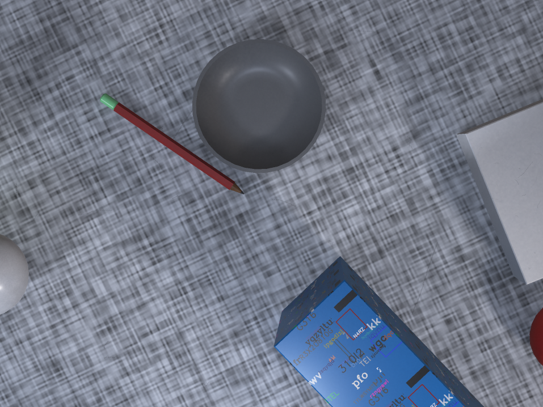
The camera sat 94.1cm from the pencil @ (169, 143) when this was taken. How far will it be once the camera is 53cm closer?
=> 41.1cm
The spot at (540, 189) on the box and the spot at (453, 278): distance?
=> approximately 10.7cm
